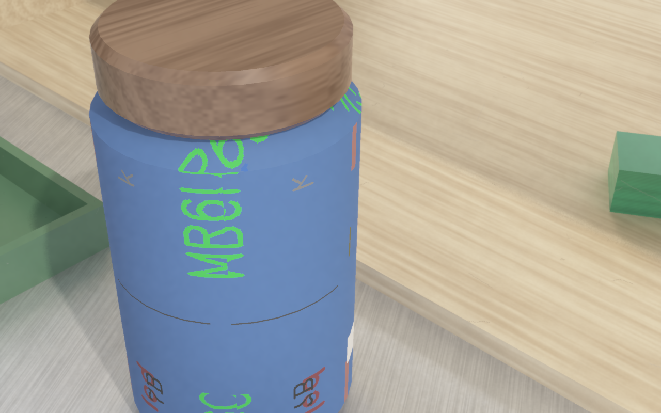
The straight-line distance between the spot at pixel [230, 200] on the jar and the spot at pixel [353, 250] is 4.5 cm.
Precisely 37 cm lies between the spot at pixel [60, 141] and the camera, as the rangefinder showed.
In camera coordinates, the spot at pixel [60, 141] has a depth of 37 cm.
